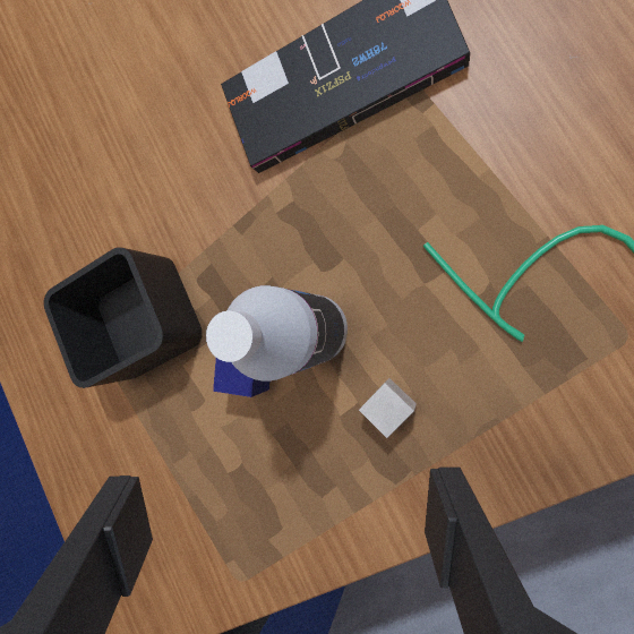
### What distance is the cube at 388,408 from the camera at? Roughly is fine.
about 37 cm

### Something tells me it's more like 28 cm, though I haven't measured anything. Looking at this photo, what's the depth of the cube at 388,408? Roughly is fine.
about 37 cm

